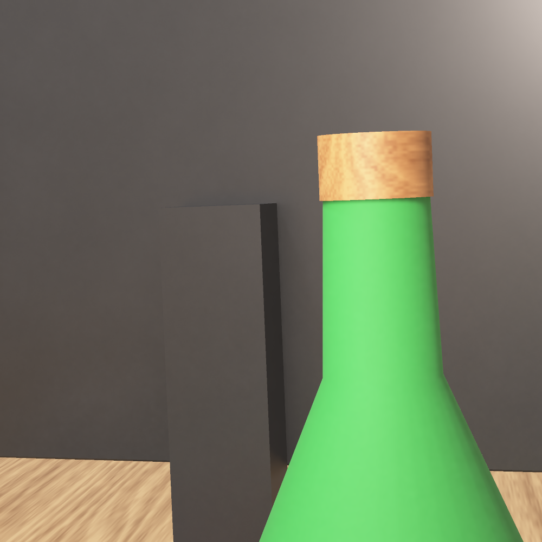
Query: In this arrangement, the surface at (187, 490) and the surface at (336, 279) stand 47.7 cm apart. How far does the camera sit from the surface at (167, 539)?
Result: 148.3 cm
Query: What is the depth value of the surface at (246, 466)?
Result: 89.9 cm
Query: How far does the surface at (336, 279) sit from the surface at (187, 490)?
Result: 47.7 cm
